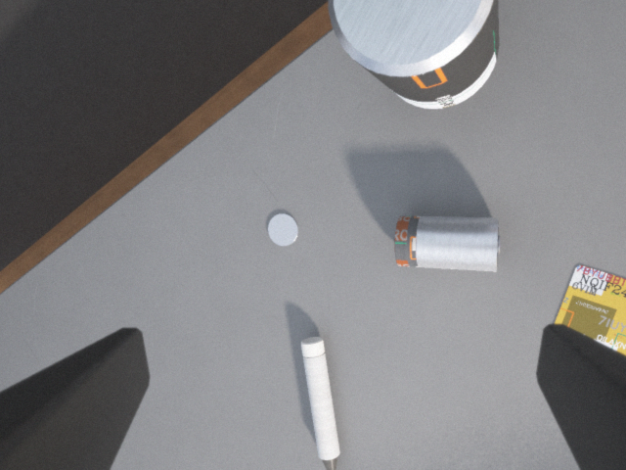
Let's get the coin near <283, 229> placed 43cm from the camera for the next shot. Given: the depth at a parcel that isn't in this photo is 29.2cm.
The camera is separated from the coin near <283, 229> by 35.5cm.
